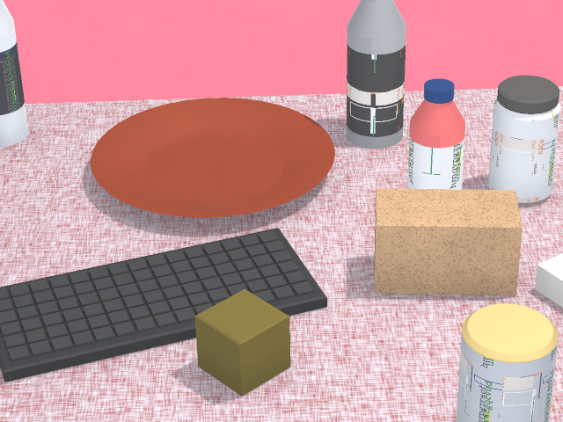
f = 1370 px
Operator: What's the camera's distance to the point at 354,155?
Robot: 59.8 inches
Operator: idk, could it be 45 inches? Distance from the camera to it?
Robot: 59.8 inches
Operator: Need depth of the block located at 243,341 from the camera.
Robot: 44.9 inches
